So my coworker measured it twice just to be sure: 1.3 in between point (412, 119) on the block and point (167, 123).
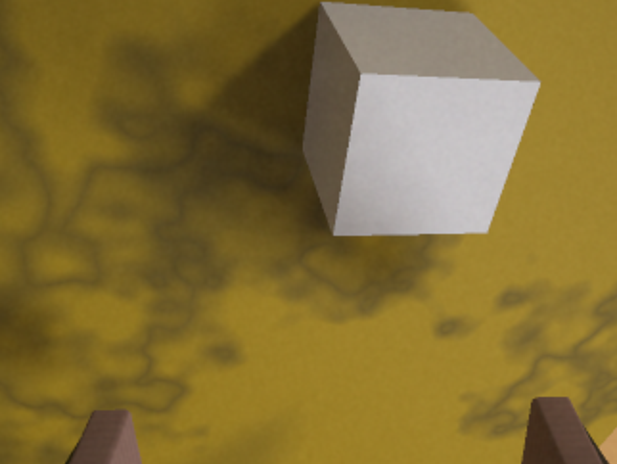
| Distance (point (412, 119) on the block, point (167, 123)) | 1.3 in |
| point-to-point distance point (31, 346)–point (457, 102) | 2.9 in |
